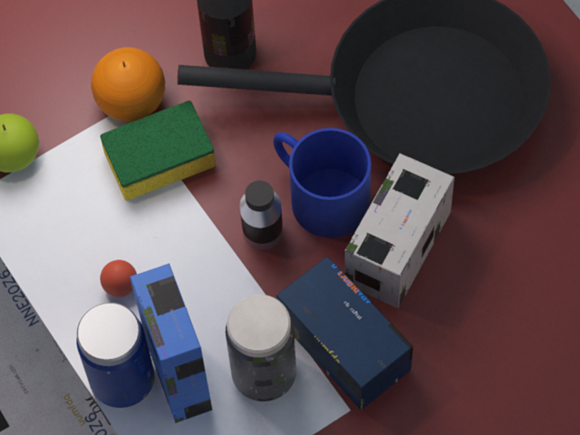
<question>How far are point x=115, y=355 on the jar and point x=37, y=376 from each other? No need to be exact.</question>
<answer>approx. 1 metre</answer>
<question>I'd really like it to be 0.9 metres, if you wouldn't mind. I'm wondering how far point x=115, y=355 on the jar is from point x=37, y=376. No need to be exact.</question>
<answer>approx. 1 metre</answer>
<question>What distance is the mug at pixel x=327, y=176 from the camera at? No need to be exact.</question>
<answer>approx. 2 metres</answer>
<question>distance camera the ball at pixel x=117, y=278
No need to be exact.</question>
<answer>approx. 1.9 metres</answer>
